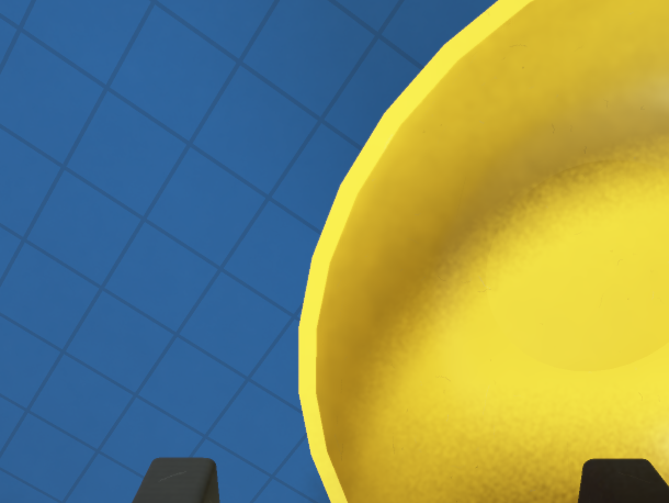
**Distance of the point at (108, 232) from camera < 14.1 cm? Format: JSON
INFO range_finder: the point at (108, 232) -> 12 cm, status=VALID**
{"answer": true}

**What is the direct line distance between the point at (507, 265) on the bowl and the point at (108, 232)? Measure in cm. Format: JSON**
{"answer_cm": 8.5}

